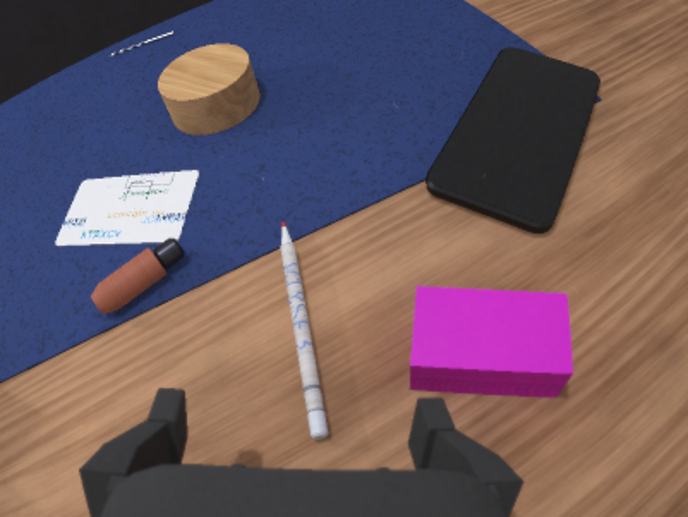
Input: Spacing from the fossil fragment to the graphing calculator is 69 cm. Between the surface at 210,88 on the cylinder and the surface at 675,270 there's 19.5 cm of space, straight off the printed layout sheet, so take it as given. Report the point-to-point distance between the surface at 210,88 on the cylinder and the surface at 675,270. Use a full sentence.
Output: In the real scene, the surface at 210,88 on the cylinder and the surface at 675,270 are separated by 19.5 cm, point to point.
